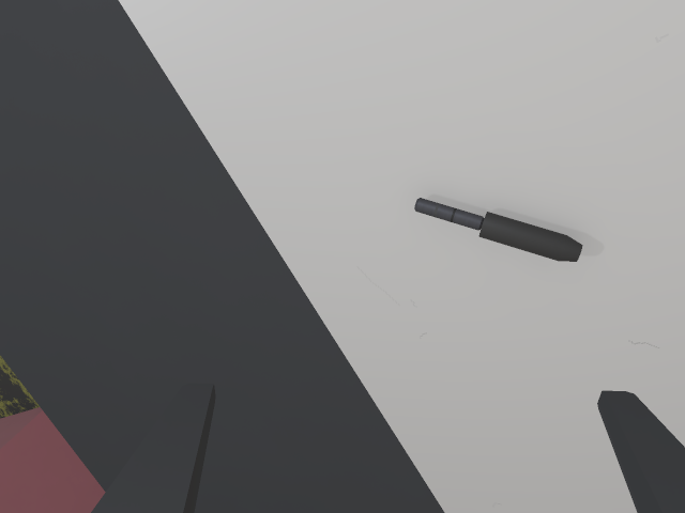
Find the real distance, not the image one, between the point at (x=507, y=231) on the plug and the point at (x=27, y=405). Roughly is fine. The vector from the point at (x=507, y=231) on the plug to the point at (x=27, y=405) has a length of 71 inches.
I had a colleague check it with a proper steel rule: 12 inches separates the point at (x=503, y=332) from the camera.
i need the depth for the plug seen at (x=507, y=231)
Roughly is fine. The camera is separated from the plug seen at (x=507, y=231) by 11 inches.
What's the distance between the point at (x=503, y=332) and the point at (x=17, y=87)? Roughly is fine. Taking depth into account, the point at (x=503, y=332) and the point at (x=17, y=87) are 11 inches apart.
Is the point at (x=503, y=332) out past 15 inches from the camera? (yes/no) No
